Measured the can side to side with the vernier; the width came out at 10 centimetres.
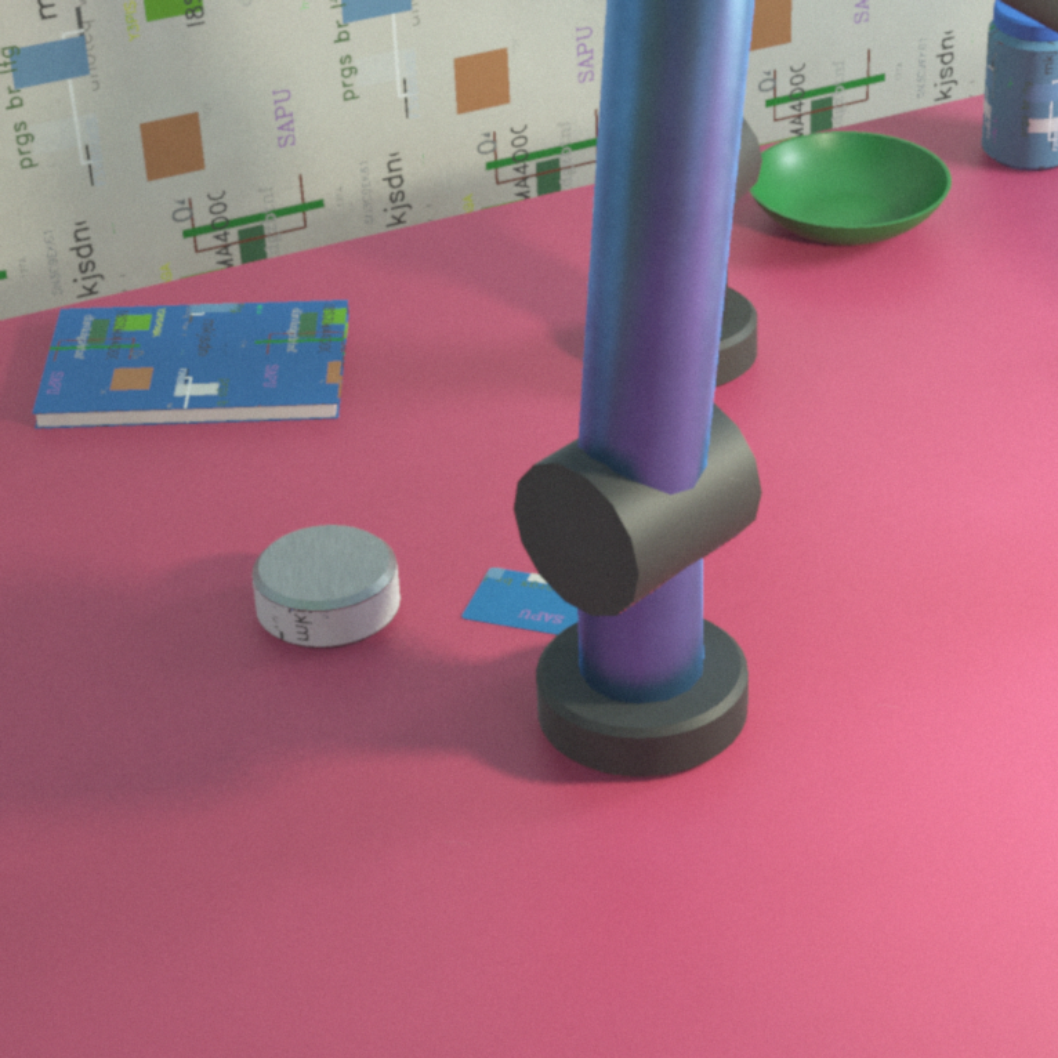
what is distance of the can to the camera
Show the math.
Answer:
Real size ≈ 10.0 cm (as stated)
Opposite edges: (254, 595), (397, 578)
Apparent size = √((397 - 254)² + (595 - 578)²) = 144 px
Focal length ≈ 2750 px
Depth = focal length · real size / apparent size = 2750 · 10.0 / 144 = 191.0 cm
